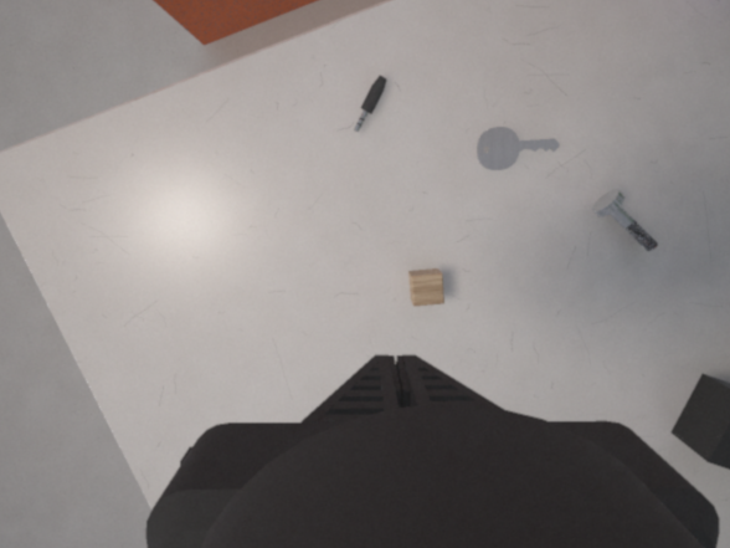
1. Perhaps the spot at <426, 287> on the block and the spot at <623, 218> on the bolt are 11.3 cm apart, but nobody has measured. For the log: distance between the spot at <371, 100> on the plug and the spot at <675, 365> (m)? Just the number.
0.28
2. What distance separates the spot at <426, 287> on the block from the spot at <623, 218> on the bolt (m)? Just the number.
0.132
